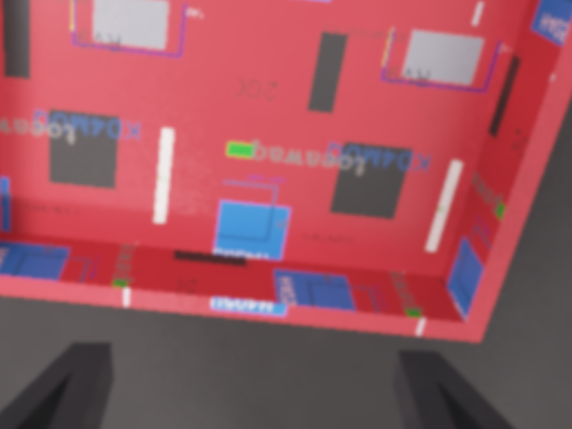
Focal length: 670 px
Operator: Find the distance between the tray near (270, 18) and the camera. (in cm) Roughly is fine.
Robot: 21 cm
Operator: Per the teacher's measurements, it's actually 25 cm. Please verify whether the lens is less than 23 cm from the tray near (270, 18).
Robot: No
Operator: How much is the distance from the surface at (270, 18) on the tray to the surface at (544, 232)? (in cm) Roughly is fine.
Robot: 16 cm
